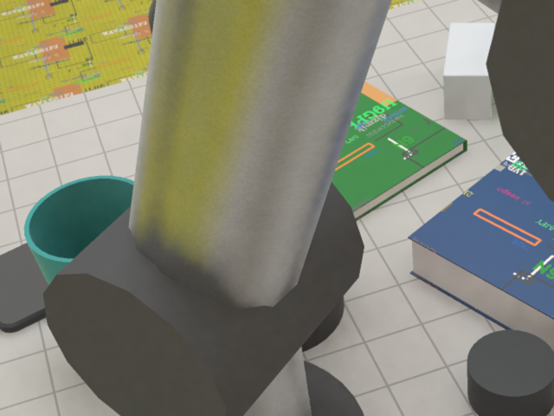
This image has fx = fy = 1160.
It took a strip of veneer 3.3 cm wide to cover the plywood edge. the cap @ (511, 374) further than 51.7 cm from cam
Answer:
Yes.
